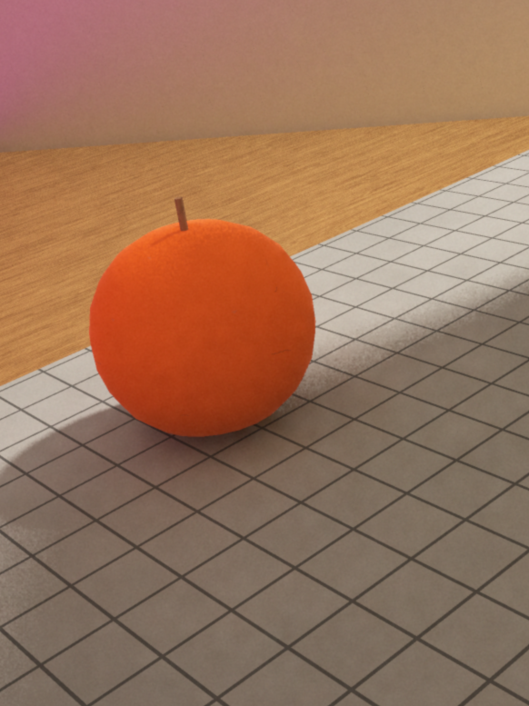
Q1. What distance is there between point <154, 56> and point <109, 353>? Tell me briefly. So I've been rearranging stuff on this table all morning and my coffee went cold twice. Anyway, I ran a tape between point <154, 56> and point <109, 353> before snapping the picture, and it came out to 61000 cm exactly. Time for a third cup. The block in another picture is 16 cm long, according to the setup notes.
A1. 61000 cm can't be right. It looks like about 331.9 cm.

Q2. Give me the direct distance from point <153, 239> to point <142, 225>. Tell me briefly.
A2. That's roughly 250.4 cm.

